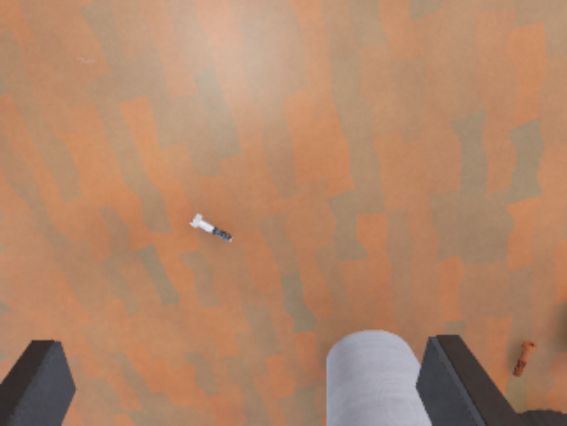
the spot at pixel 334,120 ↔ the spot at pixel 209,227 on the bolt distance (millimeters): 73
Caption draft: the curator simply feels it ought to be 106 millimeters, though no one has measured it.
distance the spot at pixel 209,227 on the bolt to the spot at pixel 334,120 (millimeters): 73
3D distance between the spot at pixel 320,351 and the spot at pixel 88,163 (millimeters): 158
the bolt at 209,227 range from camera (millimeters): 198
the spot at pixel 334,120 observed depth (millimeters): 185
